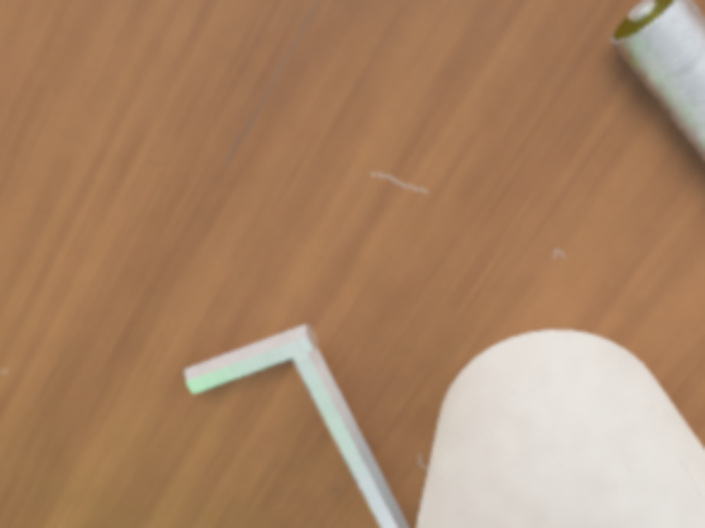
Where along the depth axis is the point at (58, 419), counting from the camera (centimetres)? 20.6
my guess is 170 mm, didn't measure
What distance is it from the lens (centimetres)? 20.6
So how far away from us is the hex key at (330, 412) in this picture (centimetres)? 19.4
